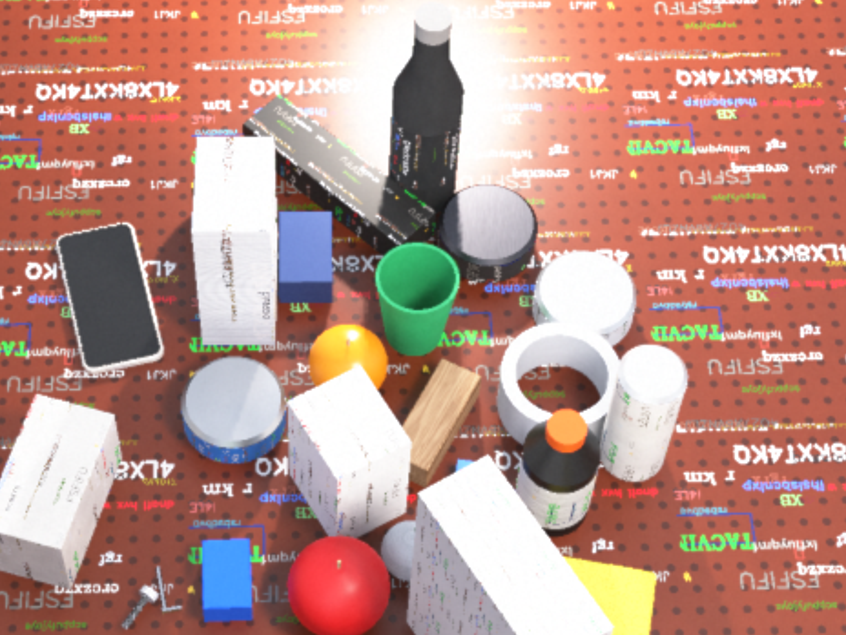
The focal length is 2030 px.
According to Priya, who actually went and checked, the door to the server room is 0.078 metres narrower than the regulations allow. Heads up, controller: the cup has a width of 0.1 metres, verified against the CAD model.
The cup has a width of 0.1 metres.
